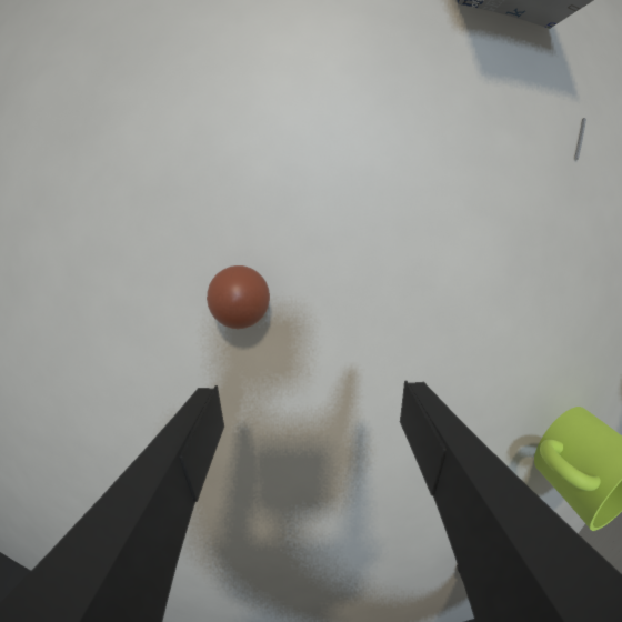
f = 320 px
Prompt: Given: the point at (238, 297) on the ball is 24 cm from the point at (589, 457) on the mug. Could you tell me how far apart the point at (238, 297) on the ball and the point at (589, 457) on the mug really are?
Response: The answer is 24 cm.

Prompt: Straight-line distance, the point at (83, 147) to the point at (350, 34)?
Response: 15.7 cm

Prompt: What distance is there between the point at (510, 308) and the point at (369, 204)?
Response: Straight line: 10.3 cm.

